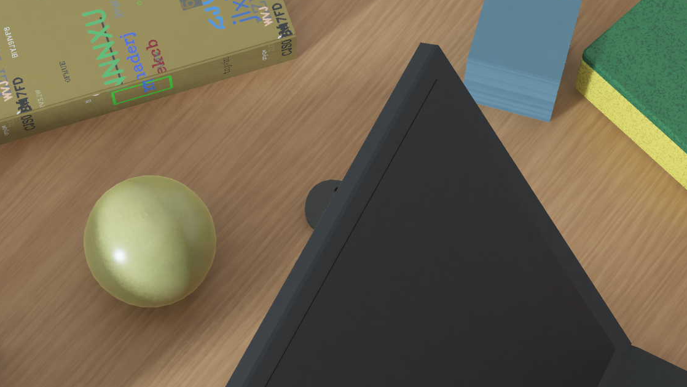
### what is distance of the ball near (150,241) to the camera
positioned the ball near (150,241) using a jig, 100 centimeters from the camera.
Seen from the camera, the ball near (150,241) lies at a depth of 100 centimeters.

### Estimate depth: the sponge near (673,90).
The distance from the camera to the sponge near (673,90) is 106.9 centimeters.

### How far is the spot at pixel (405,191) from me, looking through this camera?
The spot at pixel (405,191) is at a depth of 84.6 centimeters.

